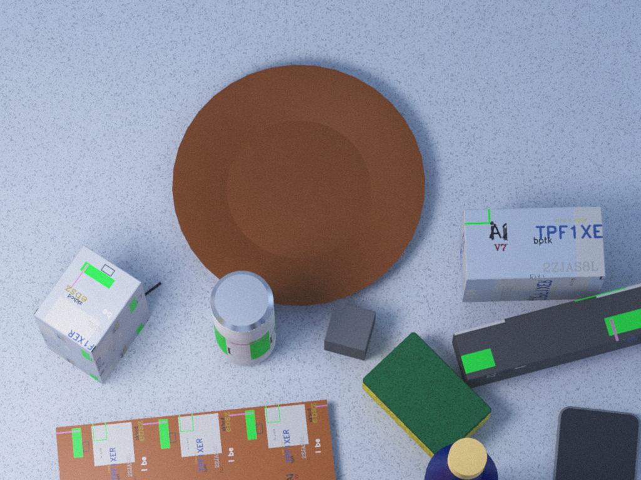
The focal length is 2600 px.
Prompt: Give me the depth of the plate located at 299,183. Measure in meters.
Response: Roughly 2.33 metres

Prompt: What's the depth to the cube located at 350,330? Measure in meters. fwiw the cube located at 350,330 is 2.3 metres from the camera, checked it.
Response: 2.3 metres

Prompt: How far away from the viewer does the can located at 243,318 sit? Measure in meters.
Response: Roughly 2.2 metres

